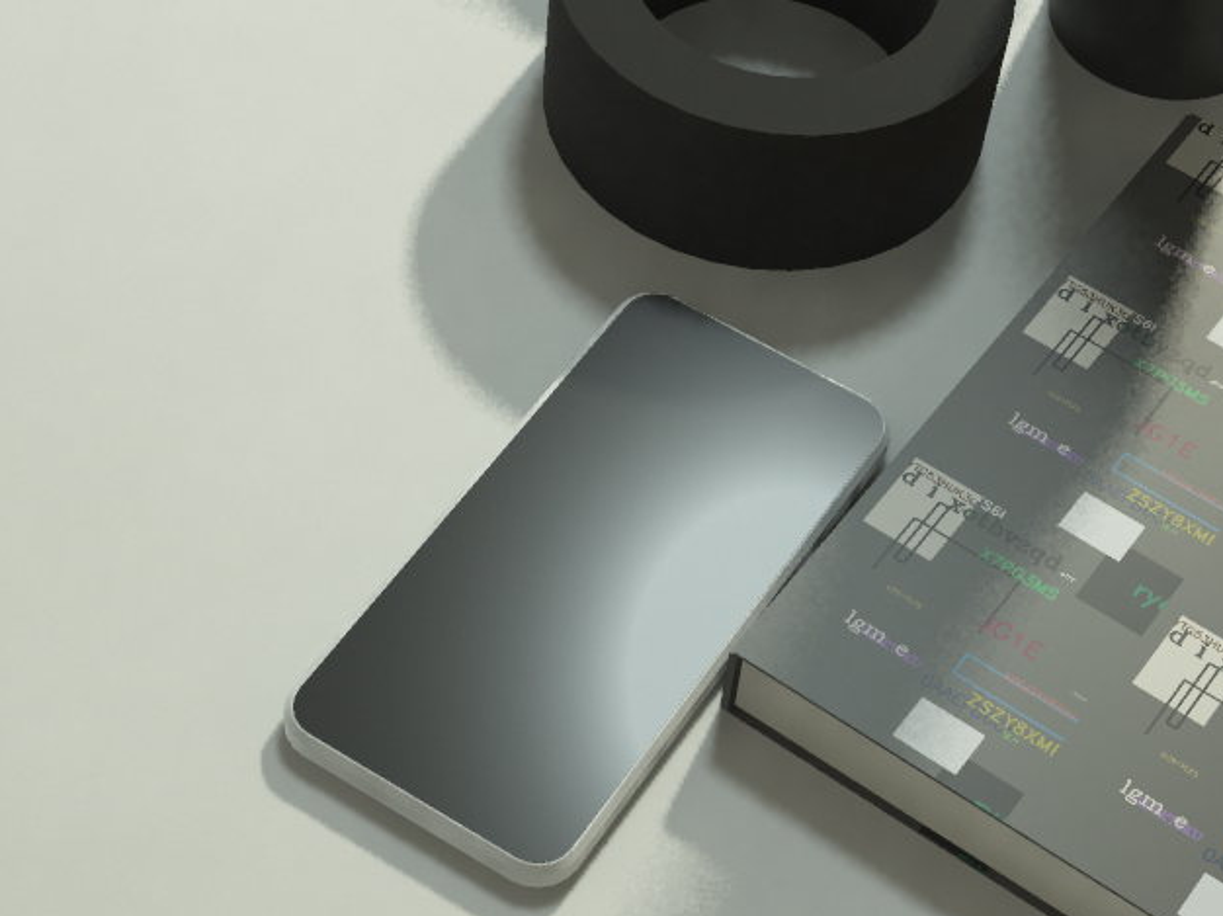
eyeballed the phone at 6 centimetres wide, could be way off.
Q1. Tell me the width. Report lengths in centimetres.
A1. Approx. 7 centimetres

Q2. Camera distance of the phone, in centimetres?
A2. Approx. 65 centimetres

